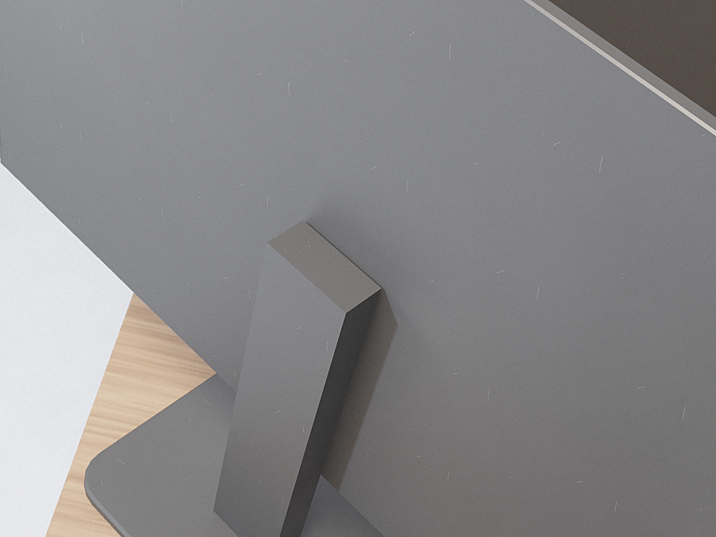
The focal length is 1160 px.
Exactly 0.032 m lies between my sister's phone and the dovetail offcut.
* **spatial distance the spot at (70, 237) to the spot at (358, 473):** 1.45 m
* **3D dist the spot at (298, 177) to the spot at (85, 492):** 0.32 m
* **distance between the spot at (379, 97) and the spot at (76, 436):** 1.38 m
